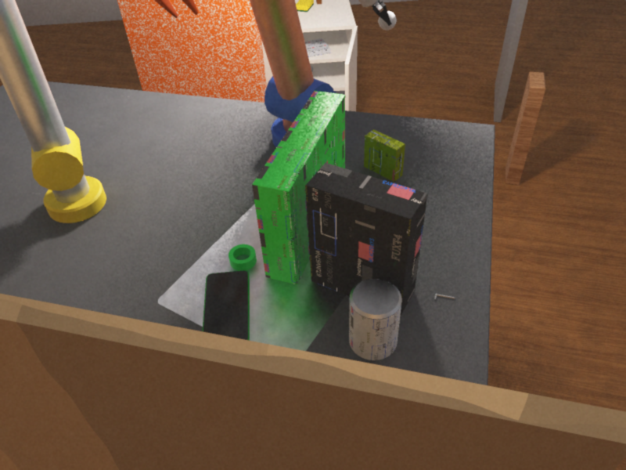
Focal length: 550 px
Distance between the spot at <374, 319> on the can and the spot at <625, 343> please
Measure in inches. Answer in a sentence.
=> A straight line from the spot at <374, 319> on the can to the spot at <625, 343> would be 61.6 inches long.
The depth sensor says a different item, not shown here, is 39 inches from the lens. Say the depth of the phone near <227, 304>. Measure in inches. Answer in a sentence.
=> The distance between the lens and the phone near <227, 304> is 36.2 inches.
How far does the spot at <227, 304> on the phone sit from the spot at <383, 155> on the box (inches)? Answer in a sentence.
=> A string stretched from the spot at <383, 155> on the box to the spot at <227, 304> on the phone would measure 17.6 inches.
